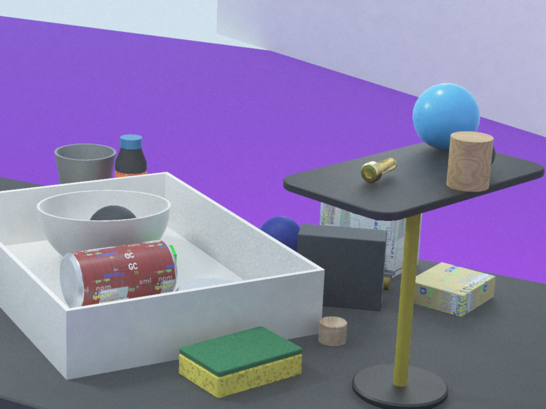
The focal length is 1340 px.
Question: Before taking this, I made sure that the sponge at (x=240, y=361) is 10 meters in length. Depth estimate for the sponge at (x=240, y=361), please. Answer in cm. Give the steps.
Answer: 10 meters can't be right, so I'll go by the picture.
True size ≈ 12.1 cm
Endpoints: (184, 377), (298, 346)
Size in pixels = √((298 - 184)² + (377 - 346)²) = 118 px
Distance = focal length × true size / size in pixels = 1340 × 12.1 / 118 = 137.4 cm
